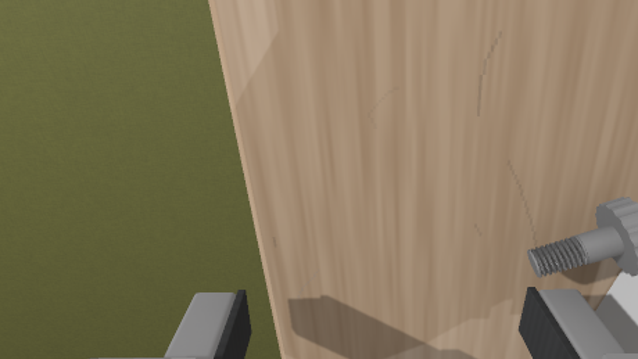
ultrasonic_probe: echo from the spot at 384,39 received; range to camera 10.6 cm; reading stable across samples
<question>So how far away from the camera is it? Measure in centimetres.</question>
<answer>10.6 cm.</answer>
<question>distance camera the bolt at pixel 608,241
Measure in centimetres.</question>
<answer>The camera is 11.1 cm from the bolt at pixel 608,241.</answer>
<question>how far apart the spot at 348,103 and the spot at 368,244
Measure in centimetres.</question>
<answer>4.7 cm</answer>
